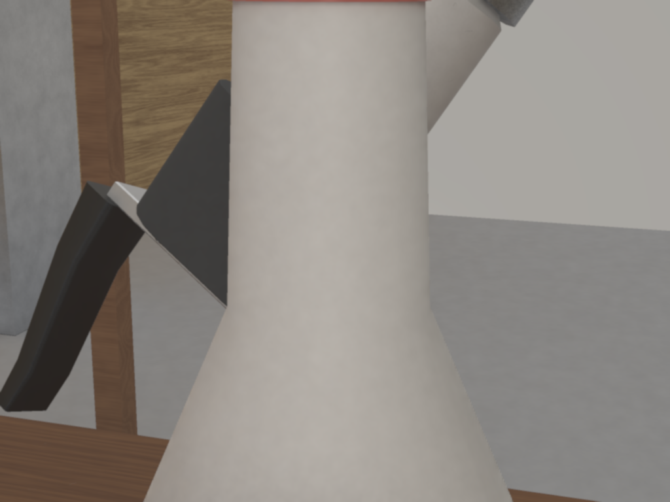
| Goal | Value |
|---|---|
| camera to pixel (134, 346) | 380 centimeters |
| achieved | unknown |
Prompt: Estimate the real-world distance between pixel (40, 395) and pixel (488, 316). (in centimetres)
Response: About 288.7 centimeters, straight-line.

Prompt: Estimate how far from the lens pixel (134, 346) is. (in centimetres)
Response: 291.4 centimeters, roughly.

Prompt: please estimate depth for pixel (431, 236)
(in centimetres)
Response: 419.1 centimeters, roughly.

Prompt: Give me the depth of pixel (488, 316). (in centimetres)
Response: Somewhere near 318 centimeters.

